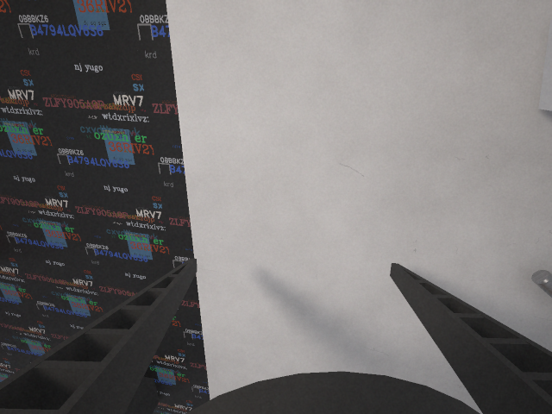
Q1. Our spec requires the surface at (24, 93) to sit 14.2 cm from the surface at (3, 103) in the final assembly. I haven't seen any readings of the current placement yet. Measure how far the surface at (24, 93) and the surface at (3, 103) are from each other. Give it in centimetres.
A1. 10 cm

